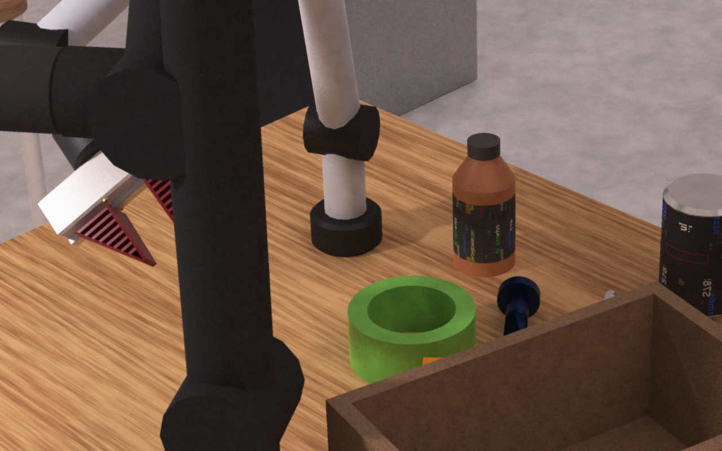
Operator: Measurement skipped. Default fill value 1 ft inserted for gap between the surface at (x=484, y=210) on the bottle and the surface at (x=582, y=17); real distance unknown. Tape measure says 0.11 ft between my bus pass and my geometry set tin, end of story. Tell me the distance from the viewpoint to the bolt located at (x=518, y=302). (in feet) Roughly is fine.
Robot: 5 ft.
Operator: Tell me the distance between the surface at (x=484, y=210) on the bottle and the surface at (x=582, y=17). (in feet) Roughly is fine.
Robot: 7 ft.
